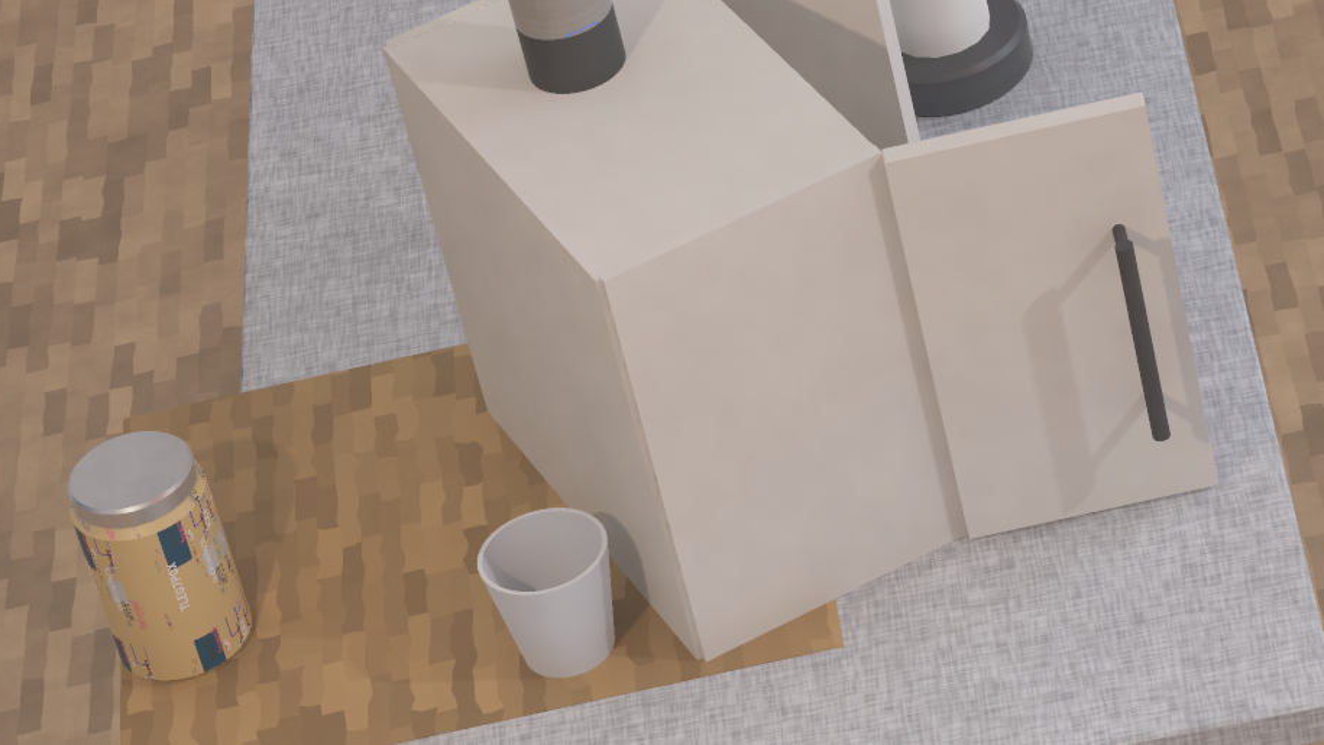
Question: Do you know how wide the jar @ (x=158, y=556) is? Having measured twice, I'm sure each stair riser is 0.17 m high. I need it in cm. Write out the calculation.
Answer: Depth ~ 318.5 cm
Edges: (92, 578), (225, 533)
Size in the image = sqrt((225 - 92)**2 + (578 - 533)**2) = 140 px
Focal length ~ 5240 px
Physical size = depth * size in the image / focal length = 318.5 * 140 / 5240 = 8.5 cm
